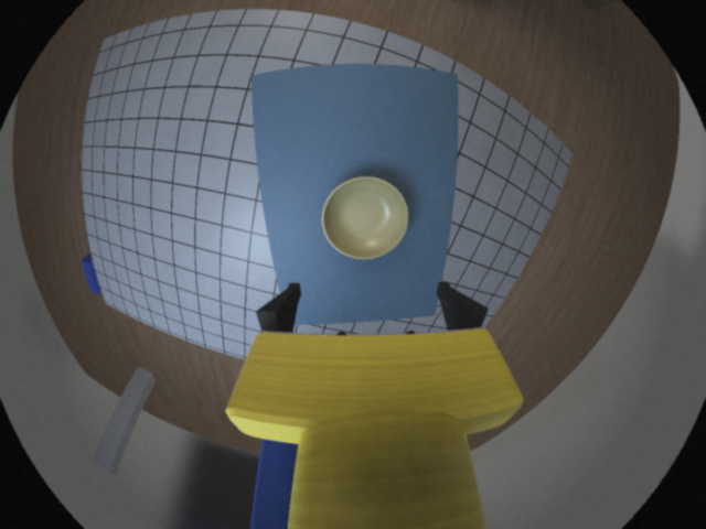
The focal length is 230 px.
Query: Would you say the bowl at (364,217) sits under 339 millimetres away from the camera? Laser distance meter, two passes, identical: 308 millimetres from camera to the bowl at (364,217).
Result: Yes.
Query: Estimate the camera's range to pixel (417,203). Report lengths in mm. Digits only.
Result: 305
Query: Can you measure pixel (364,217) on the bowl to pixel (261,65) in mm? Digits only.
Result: 250
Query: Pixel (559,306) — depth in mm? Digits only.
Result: 1294
